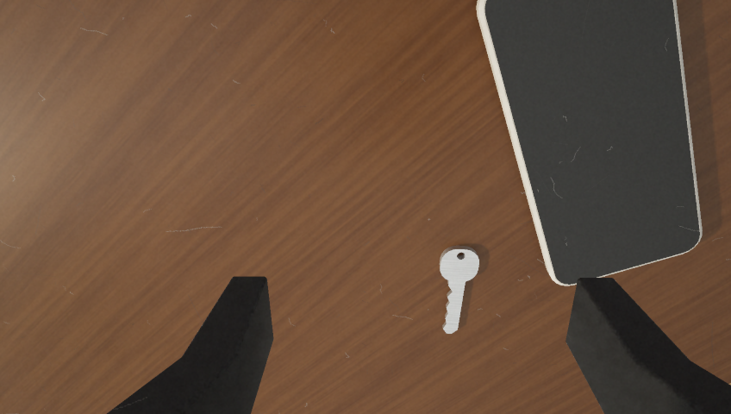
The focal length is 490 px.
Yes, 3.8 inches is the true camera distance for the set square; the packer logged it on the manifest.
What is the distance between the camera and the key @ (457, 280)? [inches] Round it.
about 9 inches
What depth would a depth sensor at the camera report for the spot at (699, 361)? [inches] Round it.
about 10 inches
